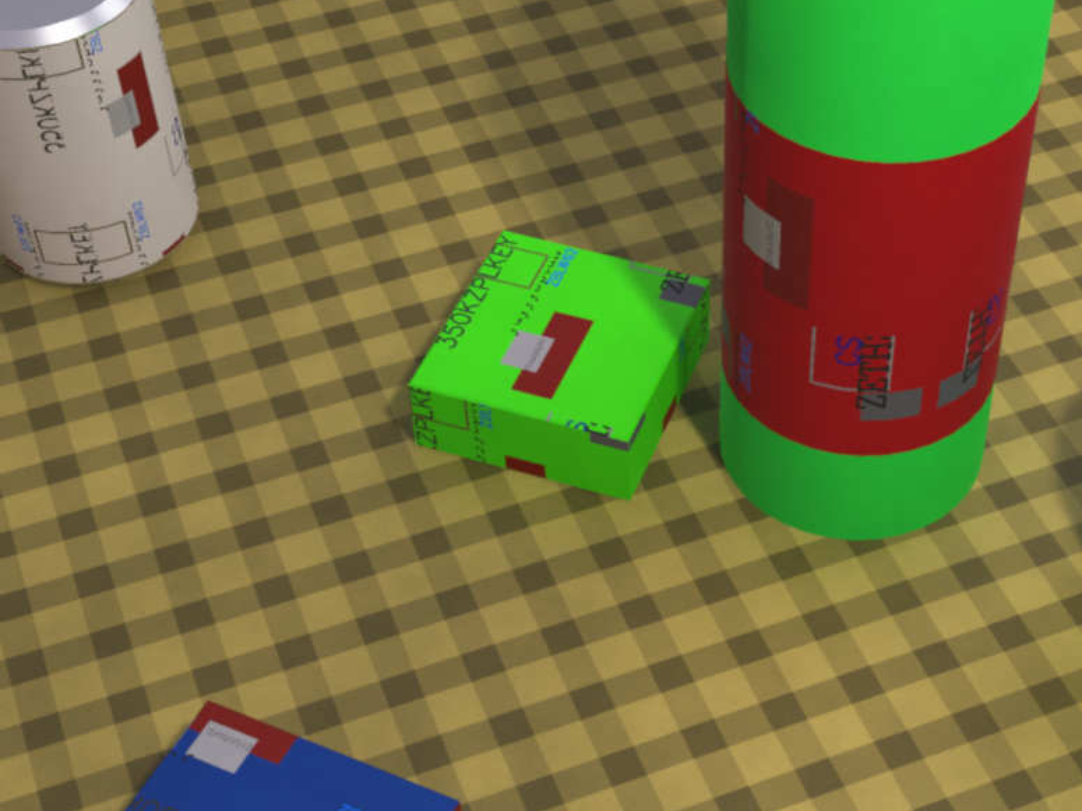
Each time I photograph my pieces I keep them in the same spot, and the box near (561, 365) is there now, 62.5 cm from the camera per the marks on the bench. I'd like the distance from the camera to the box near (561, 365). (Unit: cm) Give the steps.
Distance = 62.5 cm (as stated)
No estimate is needed, so the answer is 62.5 cm.
